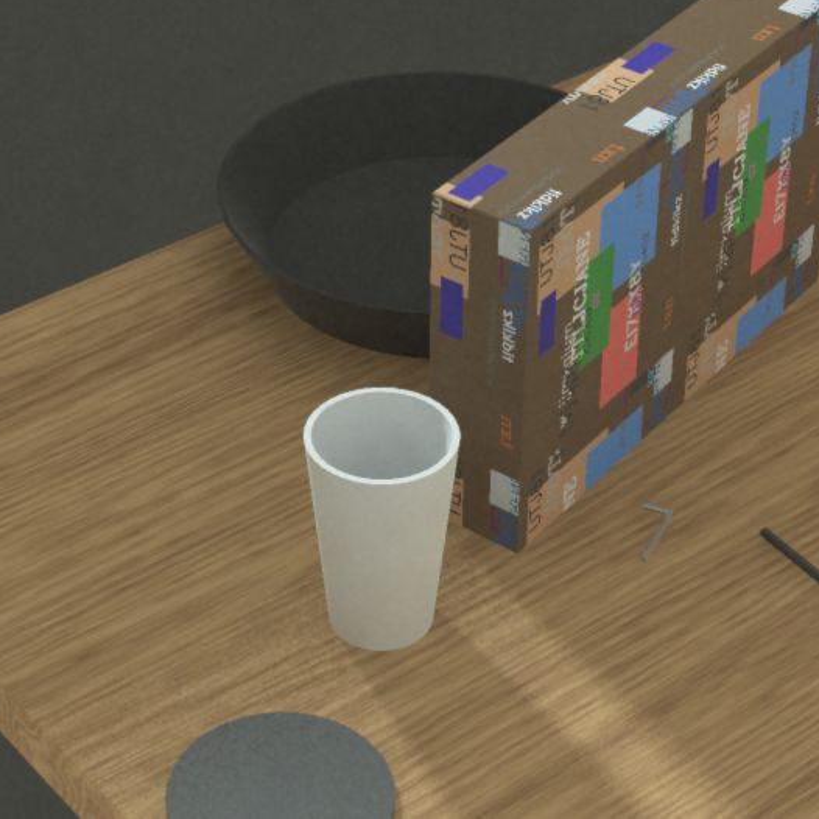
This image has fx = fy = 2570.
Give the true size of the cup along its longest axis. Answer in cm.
The overall length of the cup works out to 11.4 centimeters.
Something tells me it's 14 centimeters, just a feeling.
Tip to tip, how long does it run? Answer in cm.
The true length of the cup, not its pixel size, is 11.4 centimeters.
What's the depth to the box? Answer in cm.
Measured from the camera, the box is 116.3 centimeters away.
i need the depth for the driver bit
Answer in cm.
In camera coordinates, the driver bit has a depth of 116.4 centimeters.
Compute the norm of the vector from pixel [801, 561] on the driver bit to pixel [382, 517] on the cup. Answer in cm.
As the crow flies, pixel [801, 561] on the driver bit to pixel [382, 517] on the cup is 21.6 centimeters.
